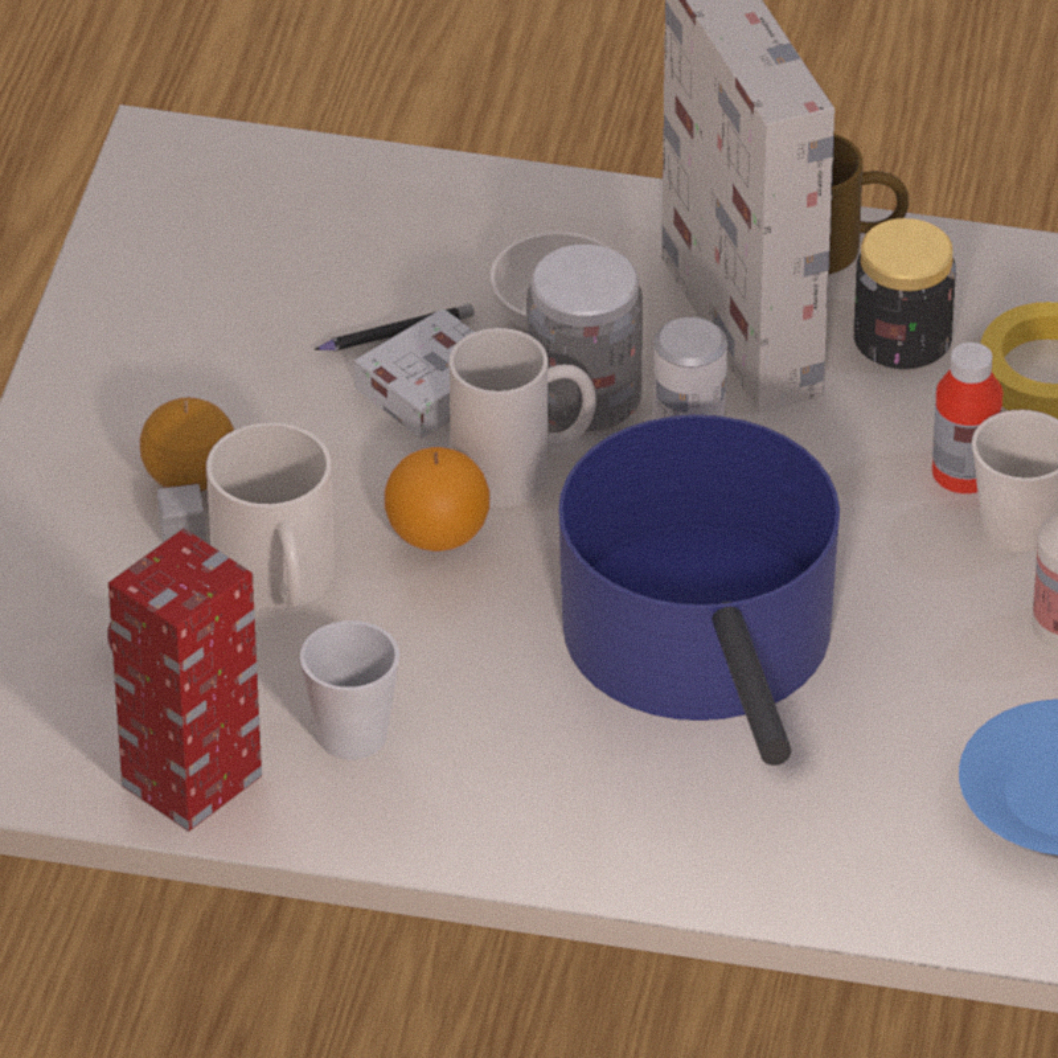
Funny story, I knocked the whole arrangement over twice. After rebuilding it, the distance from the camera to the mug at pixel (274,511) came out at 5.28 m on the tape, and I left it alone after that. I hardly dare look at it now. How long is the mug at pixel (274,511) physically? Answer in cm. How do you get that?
Distance = 528.0 cm (as stated)
Opposite edges: (267, 423), (273, 609)
Apparent size = sqrt((273 - 267)**2 + (609 - 423)**2) = 186 px
Focal length ~ 6360 px
Physical size = distance * apparent size / focal length = 528.0 * 186 / 6360 = 15.4 cm
